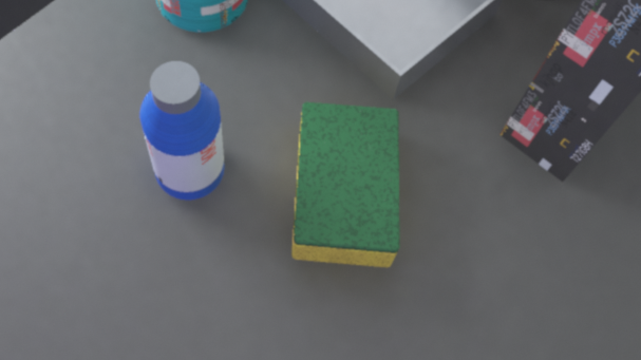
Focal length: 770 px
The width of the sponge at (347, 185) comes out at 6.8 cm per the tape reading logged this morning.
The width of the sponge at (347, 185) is 6.8 cm.
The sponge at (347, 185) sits 51.6 cm from the camera.
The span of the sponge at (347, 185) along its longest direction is 10.9 cm.
